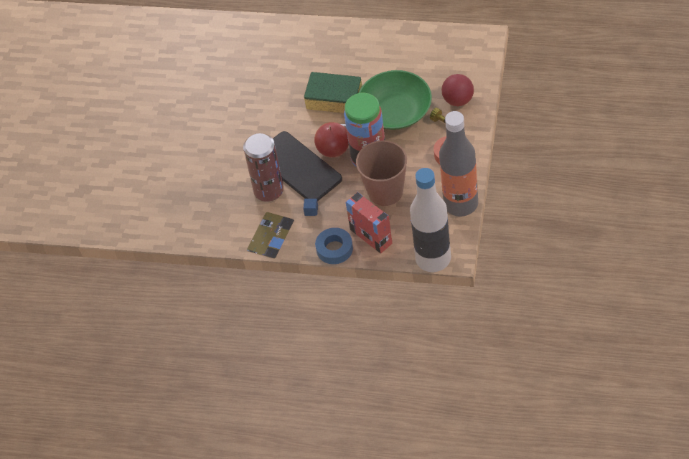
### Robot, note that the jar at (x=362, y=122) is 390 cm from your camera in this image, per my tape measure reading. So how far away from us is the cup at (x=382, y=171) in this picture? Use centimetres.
400 cm

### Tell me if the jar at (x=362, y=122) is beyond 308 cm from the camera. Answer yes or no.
yes

